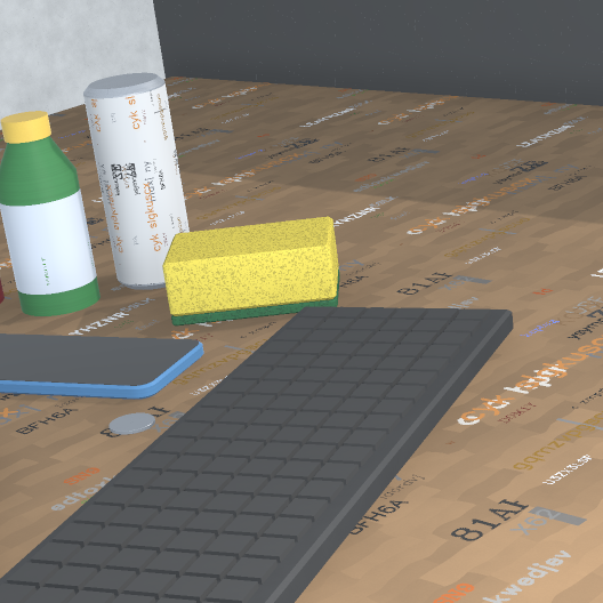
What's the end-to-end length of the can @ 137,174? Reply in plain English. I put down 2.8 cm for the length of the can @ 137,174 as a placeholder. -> The span of the can @ 137,174 along its longest direction is 13.9 cm.
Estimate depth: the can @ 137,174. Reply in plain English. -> The can @ 137,174 sits 108.6 cm from the camera.
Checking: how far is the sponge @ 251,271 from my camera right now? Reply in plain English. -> The distance between the lens and the sponge @ 251,271 is 103 cm.
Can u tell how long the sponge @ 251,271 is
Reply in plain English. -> The span of the sponge @ 251,271 along its longest direction is 10.7 cm.
